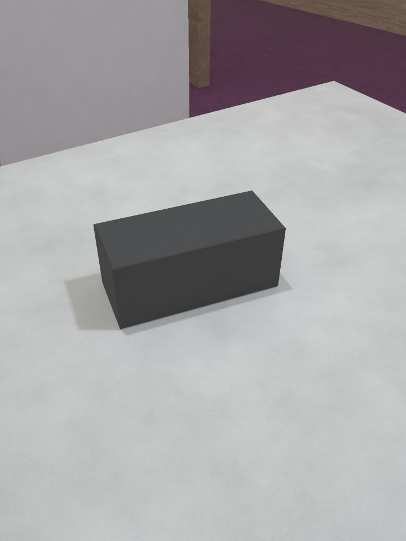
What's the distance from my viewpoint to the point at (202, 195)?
About 420 millimeters
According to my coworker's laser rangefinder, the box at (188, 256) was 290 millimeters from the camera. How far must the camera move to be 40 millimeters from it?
250 millimeters
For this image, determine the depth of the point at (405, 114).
About 540 millimeters
